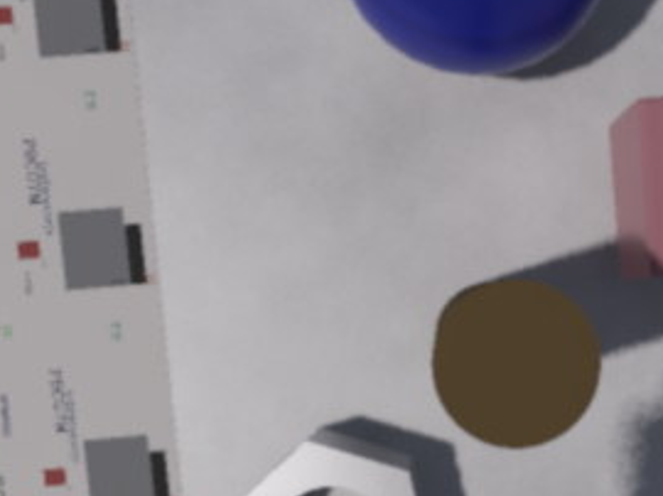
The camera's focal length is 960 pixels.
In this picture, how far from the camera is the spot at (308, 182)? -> Around 22.1 centimeters
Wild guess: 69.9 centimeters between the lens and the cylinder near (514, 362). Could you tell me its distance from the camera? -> Around 13.5 centimeters
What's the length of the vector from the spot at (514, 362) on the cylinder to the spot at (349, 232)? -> Around 9 centimeters
